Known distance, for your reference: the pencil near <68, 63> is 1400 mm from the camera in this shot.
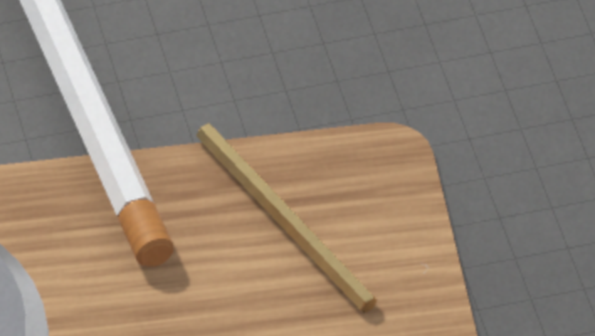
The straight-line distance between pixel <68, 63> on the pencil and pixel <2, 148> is 32 mm.
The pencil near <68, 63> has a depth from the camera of 1400 mm.
